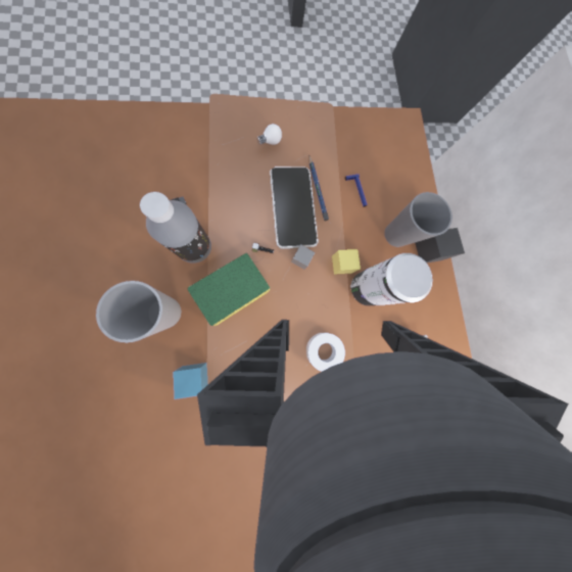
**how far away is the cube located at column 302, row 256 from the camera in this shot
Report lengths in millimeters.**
366

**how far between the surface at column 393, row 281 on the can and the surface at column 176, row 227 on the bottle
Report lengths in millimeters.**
283

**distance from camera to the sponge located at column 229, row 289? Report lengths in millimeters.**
335

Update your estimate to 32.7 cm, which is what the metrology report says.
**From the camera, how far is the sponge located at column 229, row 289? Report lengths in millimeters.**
327

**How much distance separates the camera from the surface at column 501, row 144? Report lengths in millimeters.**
492

